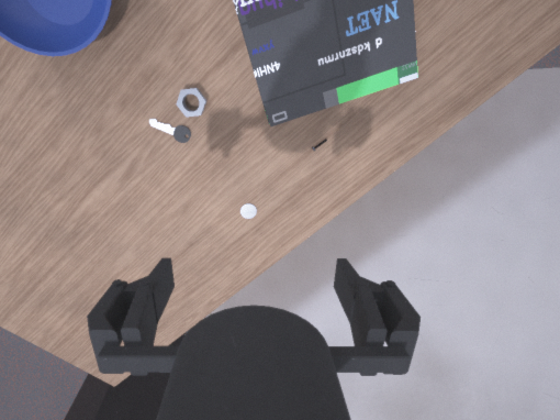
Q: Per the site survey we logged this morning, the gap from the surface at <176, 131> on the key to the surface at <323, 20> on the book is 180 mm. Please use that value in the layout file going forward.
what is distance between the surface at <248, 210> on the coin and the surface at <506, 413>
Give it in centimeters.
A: about 31 centimeters
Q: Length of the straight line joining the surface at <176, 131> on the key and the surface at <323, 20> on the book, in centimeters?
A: 18 centimeters
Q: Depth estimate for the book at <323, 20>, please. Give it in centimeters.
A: about 24.9 centimeters
